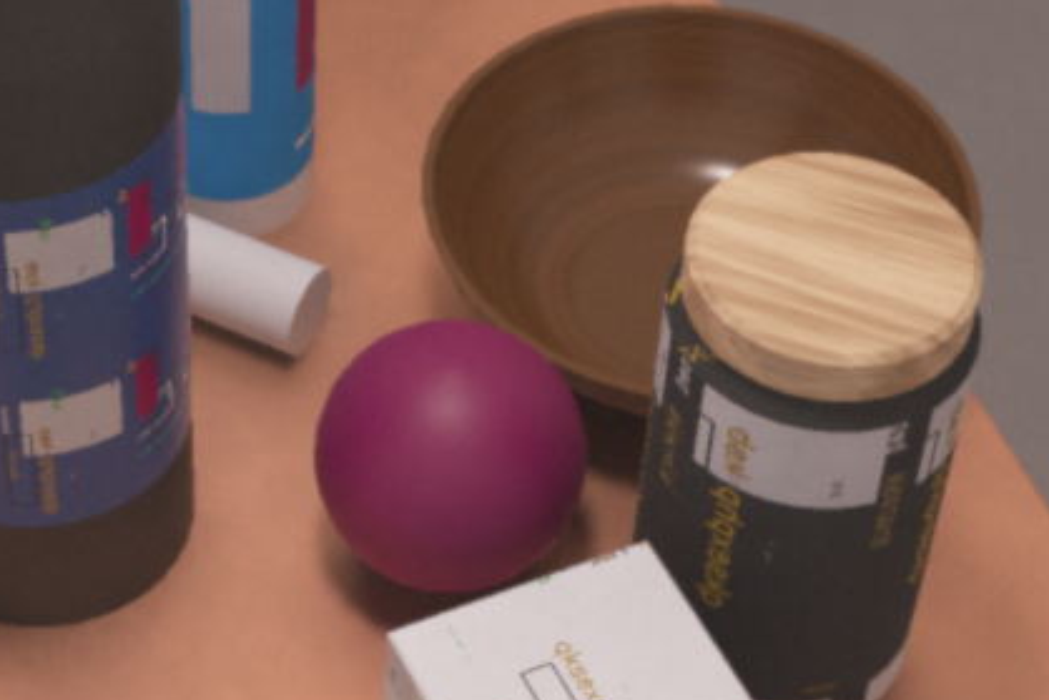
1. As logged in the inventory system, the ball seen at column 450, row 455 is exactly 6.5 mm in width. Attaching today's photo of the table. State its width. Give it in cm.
That 6.5 mm doesn't fit this picture. I'd estimate 6.5 cm.
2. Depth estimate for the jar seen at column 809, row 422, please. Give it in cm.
Depth: 66.2 cm.
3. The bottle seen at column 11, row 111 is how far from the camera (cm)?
The bottle seen at column 11, row 111 sits about 64.4 cm away.
